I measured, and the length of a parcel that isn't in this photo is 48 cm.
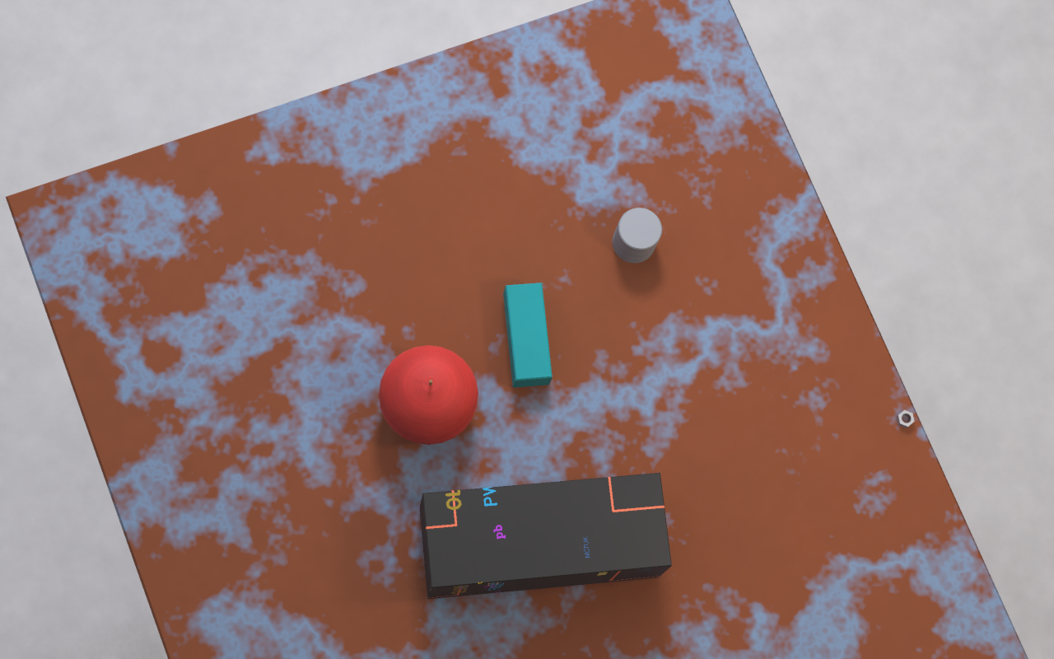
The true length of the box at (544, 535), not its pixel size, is 19 cm.
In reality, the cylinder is 4 cm wide.
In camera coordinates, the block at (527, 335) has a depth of 159 cm.
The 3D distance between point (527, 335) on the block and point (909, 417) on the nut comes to 34 cm.
